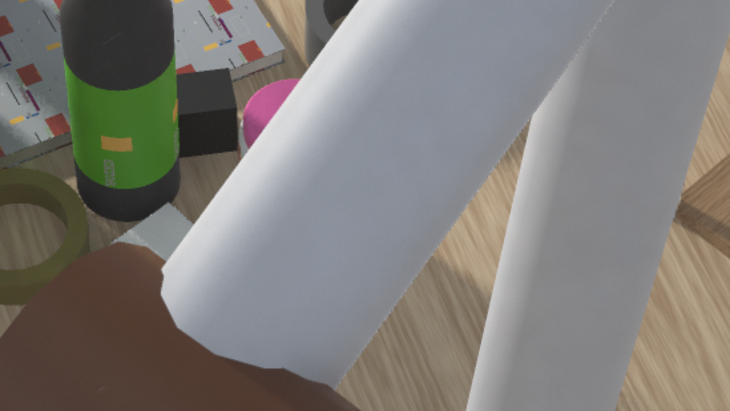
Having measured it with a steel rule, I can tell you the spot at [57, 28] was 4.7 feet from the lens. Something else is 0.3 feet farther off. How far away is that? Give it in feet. 5 feet.
